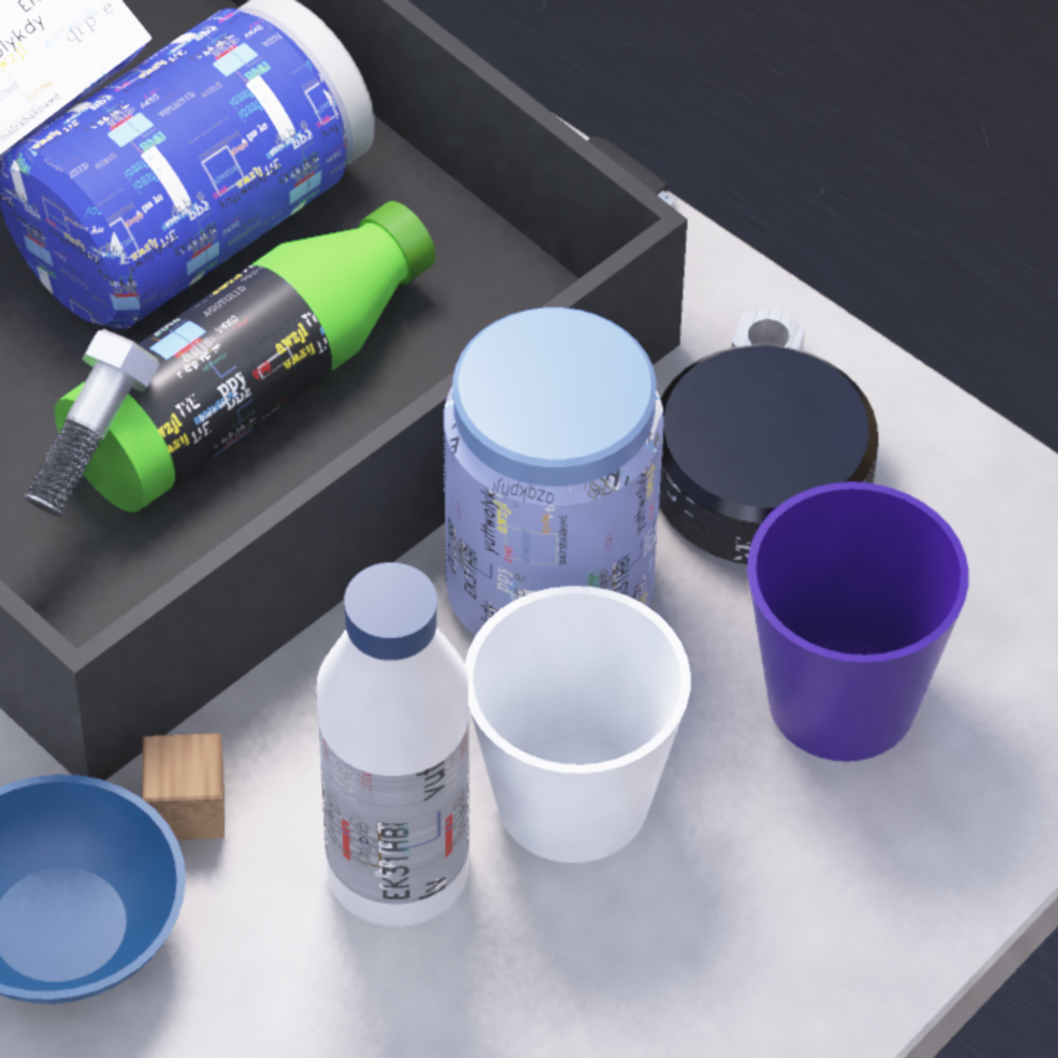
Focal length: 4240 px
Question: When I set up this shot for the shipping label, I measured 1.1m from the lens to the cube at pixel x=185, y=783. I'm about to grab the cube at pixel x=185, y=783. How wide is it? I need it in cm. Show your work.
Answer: Depth = 110.0 cm (as stated)
Endpoints: (143, 786), (224, 786)
Size in the image = 224 − 143 = 81 px
True size = depth × size in the image / focal length = 110.0 × 81 / 4240 = 2.1 cm
